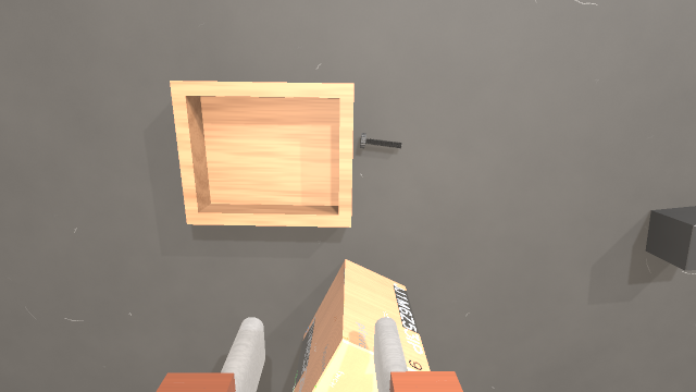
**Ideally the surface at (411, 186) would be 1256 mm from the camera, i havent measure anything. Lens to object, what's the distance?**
around 226 mm

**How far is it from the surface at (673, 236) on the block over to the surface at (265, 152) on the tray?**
around 267 mm

